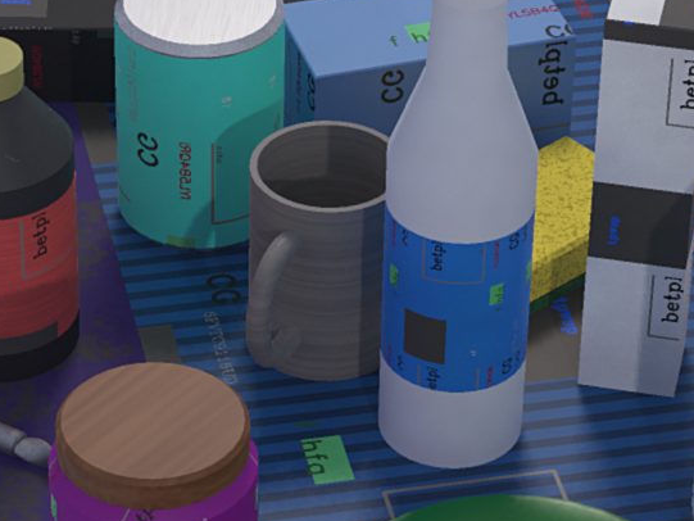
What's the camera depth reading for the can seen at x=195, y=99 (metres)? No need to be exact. 1.6 m
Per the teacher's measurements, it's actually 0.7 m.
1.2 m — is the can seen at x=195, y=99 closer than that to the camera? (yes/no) Yes
